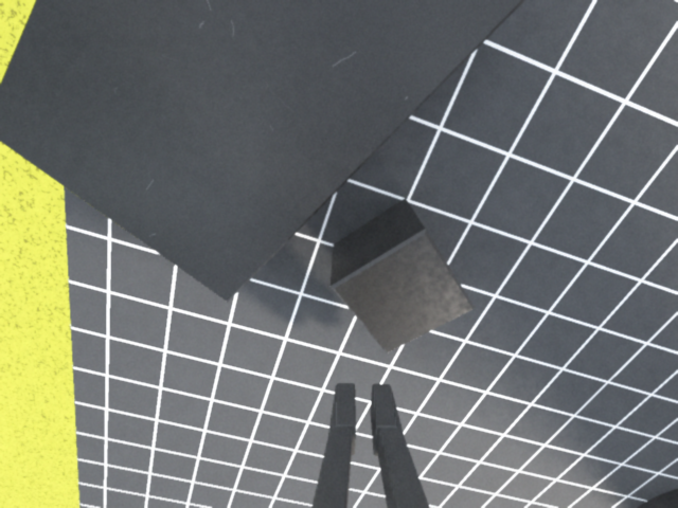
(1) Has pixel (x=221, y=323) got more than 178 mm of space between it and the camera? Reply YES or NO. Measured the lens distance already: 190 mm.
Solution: YES.
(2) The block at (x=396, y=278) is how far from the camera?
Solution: 124 mm.
